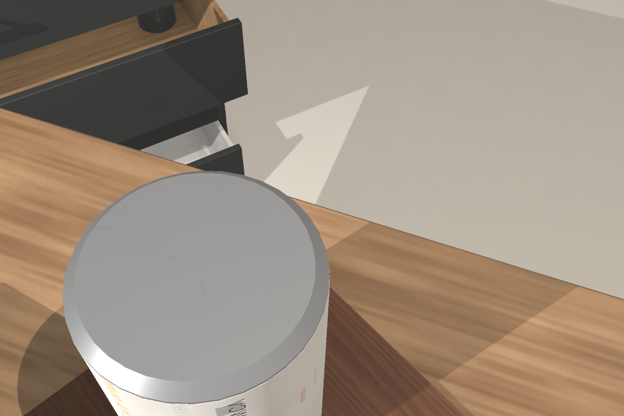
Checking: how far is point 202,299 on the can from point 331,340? about 12.3 cm
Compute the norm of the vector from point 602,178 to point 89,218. about 128.2 cm
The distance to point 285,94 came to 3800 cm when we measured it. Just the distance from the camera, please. That 3800 cm doesn't fit this picture. I'd estimate 154.7 cm.
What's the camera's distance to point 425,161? about 144.3 cm
